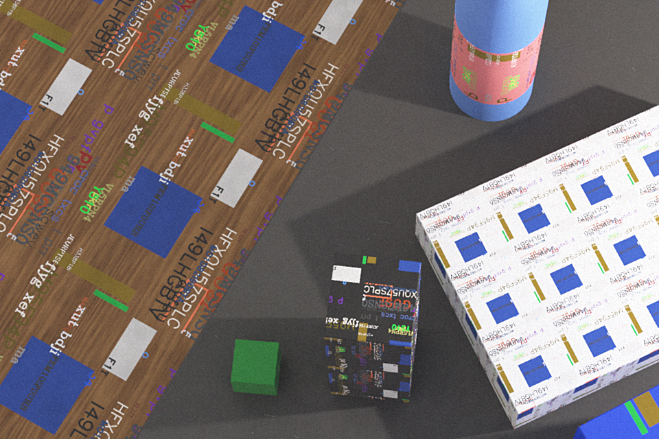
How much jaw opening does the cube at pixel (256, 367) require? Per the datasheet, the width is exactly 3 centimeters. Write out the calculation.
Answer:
True size ≈ 3.0 cm (given)
No estimate is needed, so the answer is 3.0 cm.
